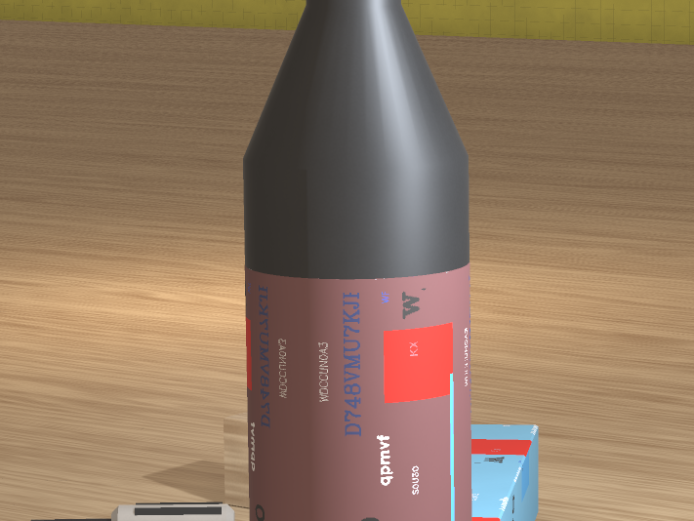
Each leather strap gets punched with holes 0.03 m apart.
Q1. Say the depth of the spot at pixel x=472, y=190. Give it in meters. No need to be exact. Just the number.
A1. 2.44

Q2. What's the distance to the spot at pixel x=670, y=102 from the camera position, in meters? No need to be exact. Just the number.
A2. 3.16

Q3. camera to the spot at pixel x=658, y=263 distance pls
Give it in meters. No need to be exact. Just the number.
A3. 2.03

